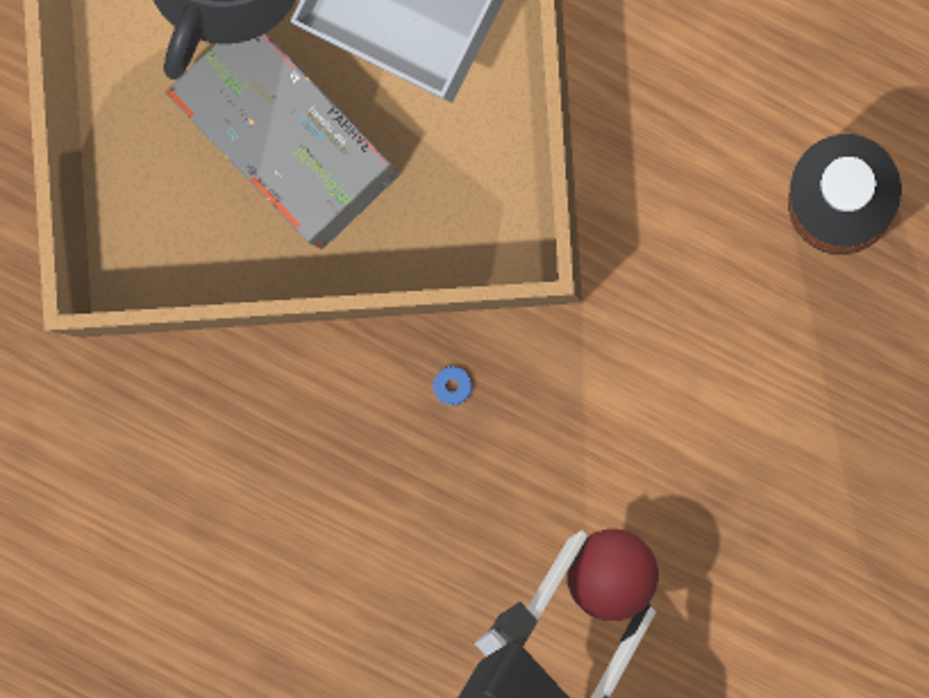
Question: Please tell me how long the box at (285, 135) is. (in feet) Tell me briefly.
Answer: It's 0.4ft long.

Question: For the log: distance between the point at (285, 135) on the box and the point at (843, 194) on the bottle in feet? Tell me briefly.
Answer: About 1.1ft, straight-line.

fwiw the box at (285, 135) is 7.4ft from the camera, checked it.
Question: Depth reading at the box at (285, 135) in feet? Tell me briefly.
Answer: 7.4ft.

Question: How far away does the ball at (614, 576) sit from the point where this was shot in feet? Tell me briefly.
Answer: 7.2ft.

